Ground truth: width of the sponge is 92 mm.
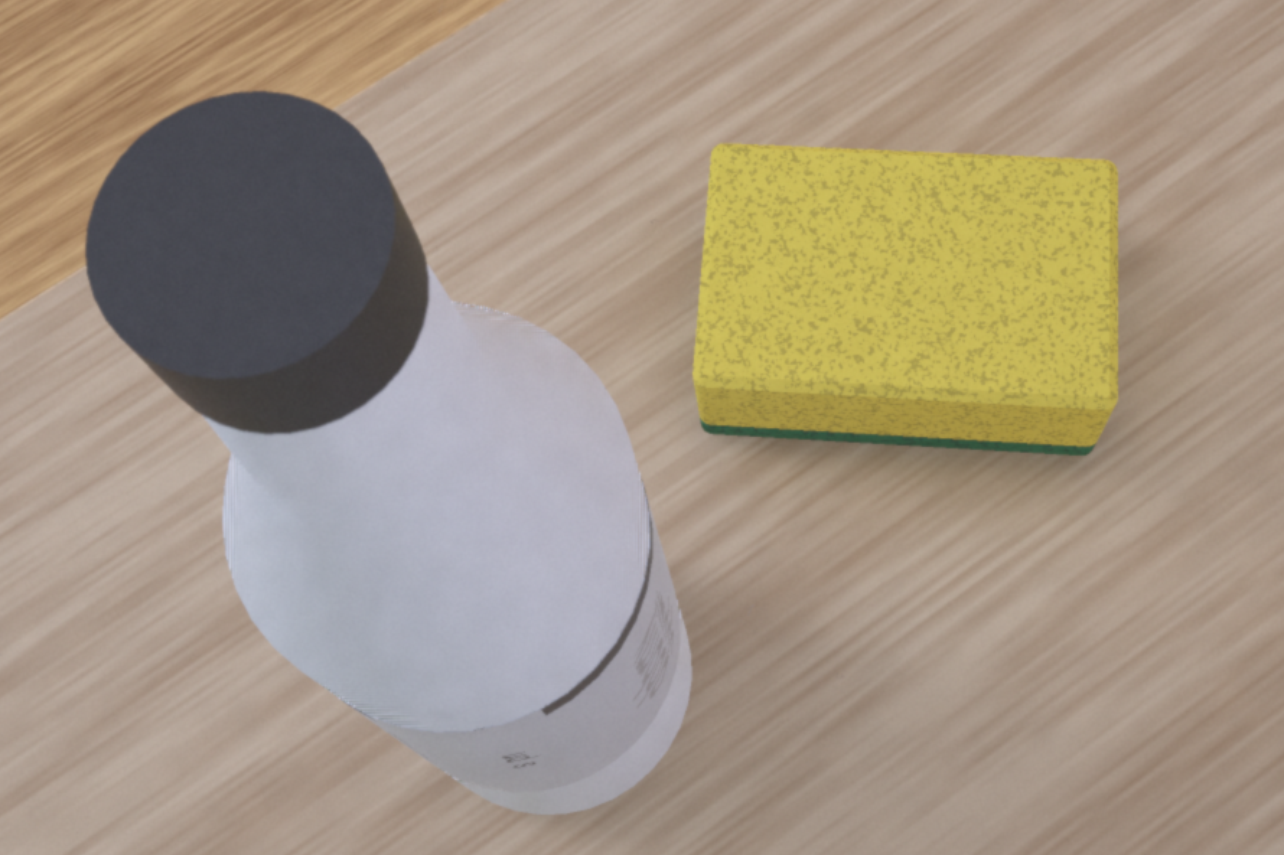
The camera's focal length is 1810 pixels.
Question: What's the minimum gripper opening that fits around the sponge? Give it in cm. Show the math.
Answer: Physical size = 9.2 cm (as stated)
So the width is 9.2 cm.
